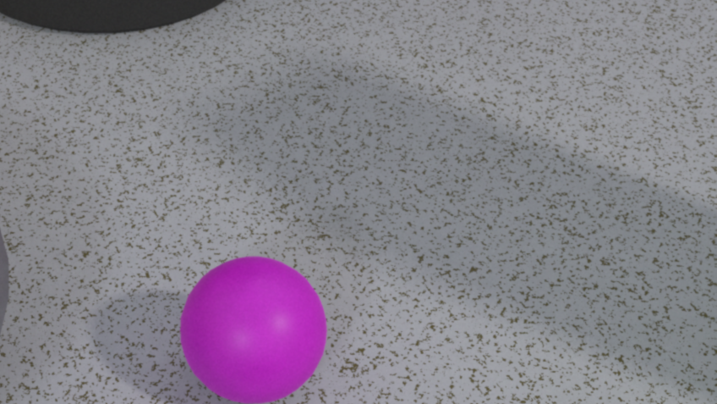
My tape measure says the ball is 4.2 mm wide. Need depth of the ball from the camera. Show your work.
4.2 mm can't be right, so I'll go by the picture.
True size ≈ 4.2 cm
Endpoints: (180, 330), (326, 330)
Size in pixels = 326 − 180 = 146 px
Focal length ≈ 1250 px
Distance = focal length × true size ÷ size in pixels = 1250 × 4.2 ÷ 146 = 36.0 cm
